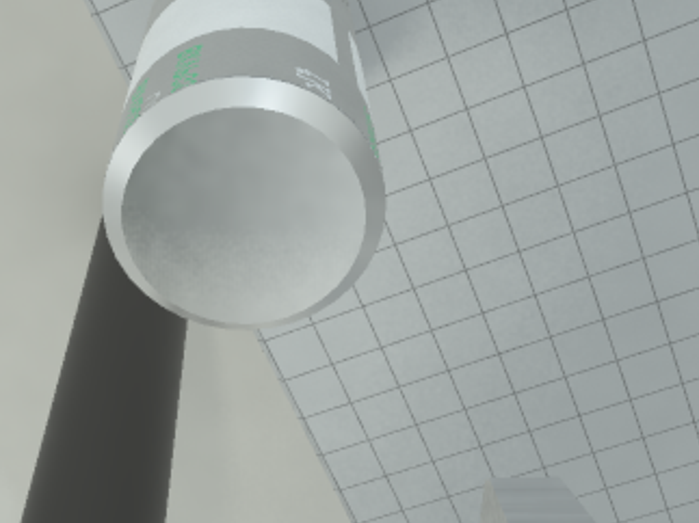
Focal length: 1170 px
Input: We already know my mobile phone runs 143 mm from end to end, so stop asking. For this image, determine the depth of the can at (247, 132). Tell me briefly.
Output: The can at (247, 132) sits about 207 mm away.
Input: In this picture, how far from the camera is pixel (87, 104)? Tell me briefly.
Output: I'd say 1007 mm.
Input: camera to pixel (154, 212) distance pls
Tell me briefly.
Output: Its depth is about 214 mm.
